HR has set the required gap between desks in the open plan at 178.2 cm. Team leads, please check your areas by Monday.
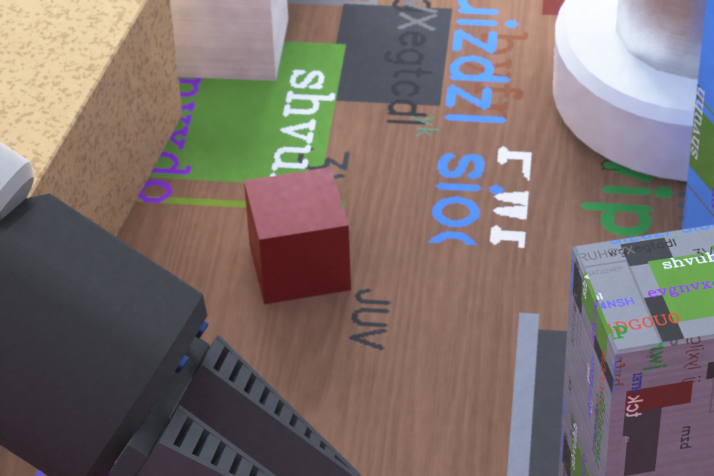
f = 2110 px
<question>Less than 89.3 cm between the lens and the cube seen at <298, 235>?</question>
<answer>yep</answer>
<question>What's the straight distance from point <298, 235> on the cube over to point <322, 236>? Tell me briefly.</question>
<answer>Somewhere around 0.9 cm.</answer>
